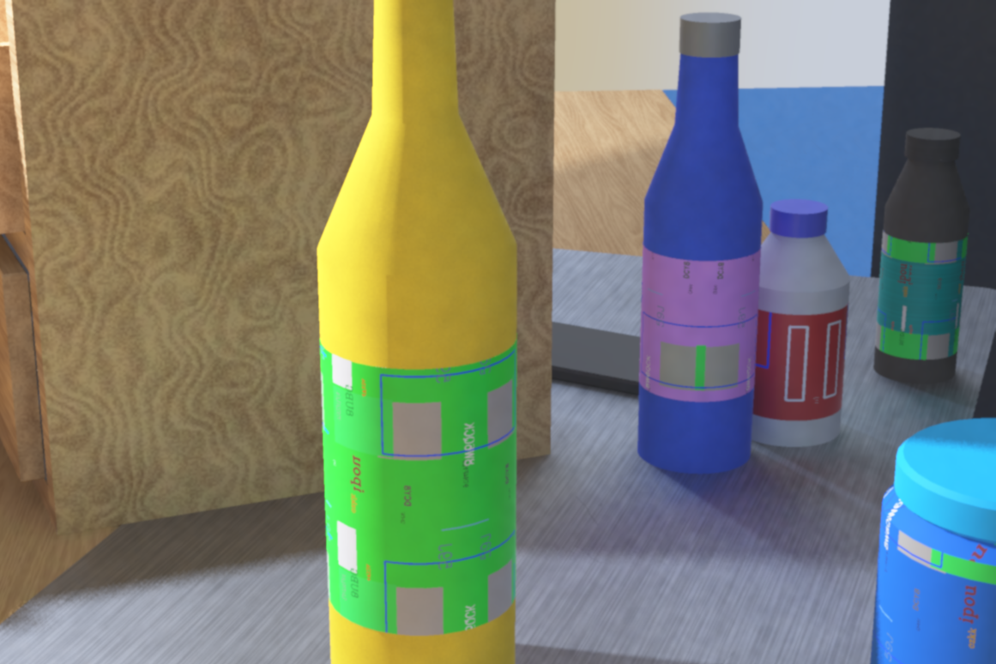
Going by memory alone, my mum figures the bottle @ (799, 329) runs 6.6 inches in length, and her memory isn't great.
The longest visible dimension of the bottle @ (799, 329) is 5.2 inches.
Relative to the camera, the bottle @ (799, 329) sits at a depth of 39.1 inches.
